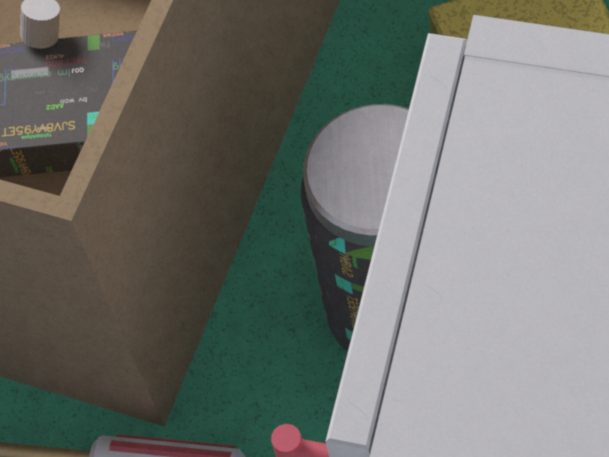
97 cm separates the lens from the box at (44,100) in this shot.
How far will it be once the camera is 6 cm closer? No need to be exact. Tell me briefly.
That comes to 91 cm.
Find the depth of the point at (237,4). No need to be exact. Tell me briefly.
84 cm.
